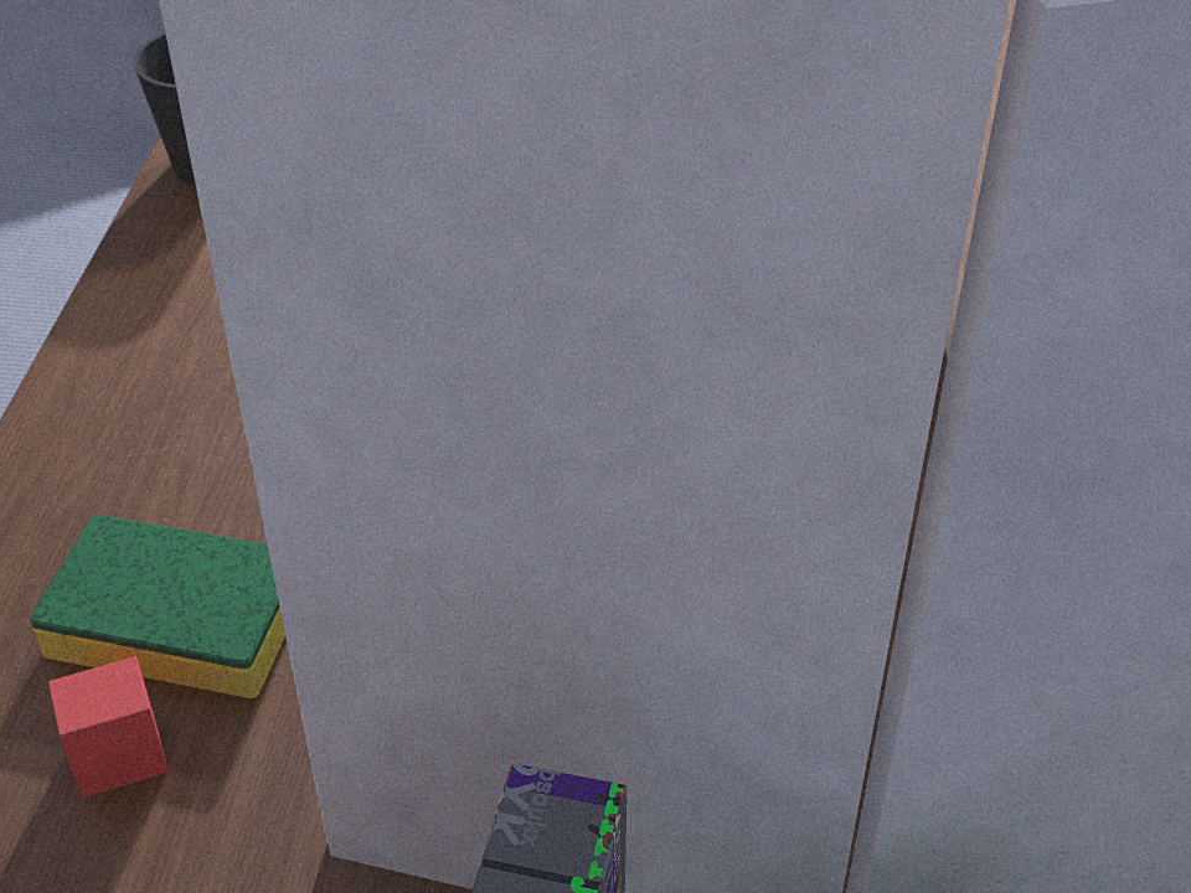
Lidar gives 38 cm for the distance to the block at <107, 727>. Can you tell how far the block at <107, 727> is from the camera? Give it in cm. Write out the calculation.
Distance from the camera = 38.0 cm (your figure)
So the depth is 38.0 cm.
